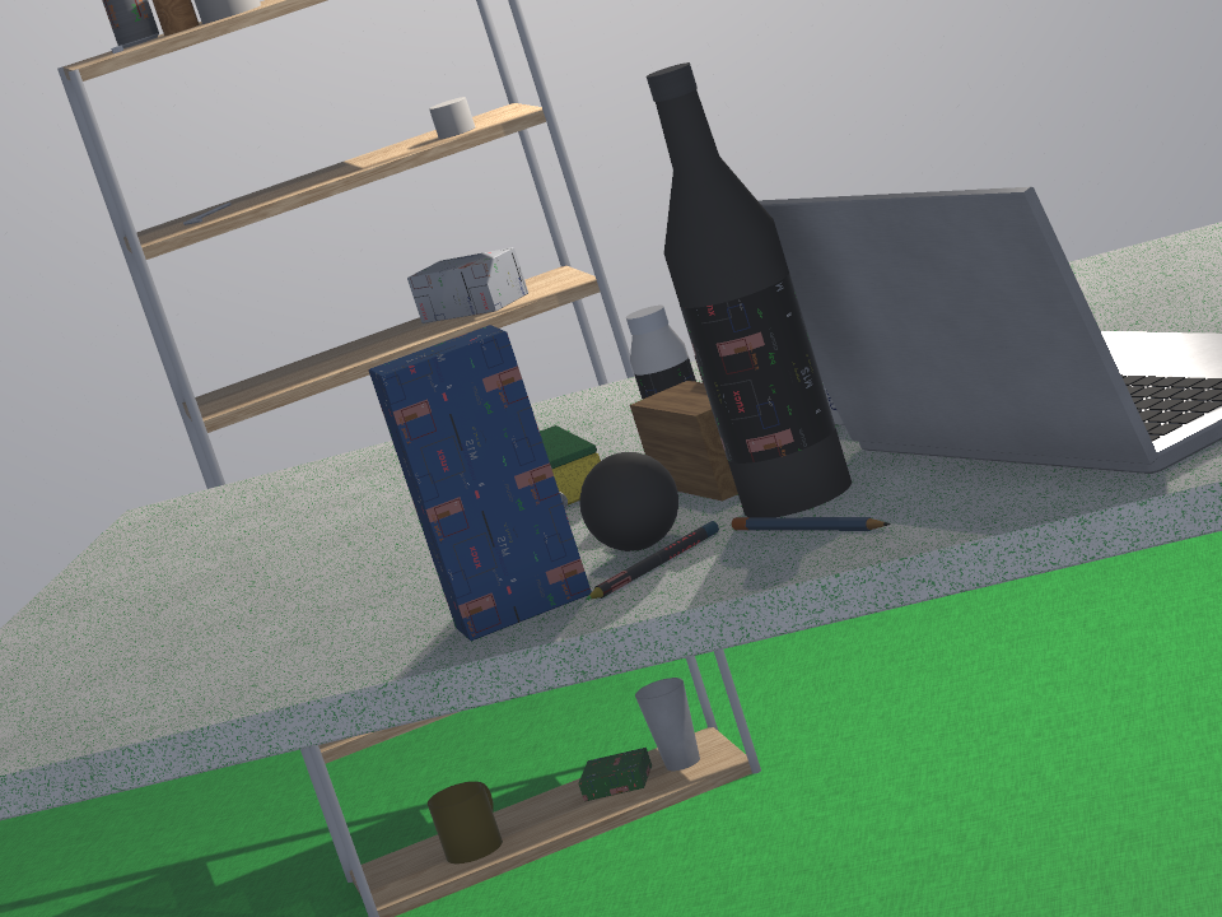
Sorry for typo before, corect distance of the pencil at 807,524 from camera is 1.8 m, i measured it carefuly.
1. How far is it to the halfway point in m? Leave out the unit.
0.9
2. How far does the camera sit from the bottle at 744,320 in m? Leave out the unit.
1.8
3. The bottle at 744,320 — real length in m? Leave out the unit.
0.3
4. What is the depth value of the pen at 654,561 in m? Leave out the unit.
1.8
